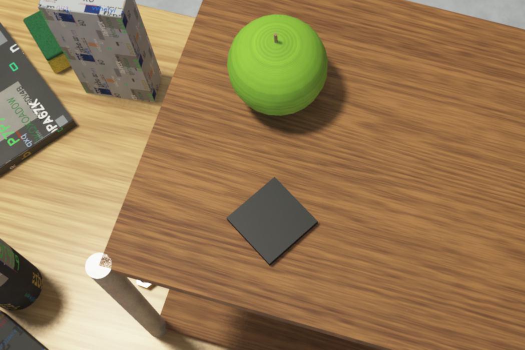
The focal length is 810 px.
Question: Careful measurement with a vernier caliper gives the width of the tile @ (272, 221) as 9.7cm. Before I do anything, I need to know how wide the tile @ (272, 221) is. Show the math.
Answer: Physical size = 9.7 cm, as given
No estimate is needed, so the answer is 9.7 cm.
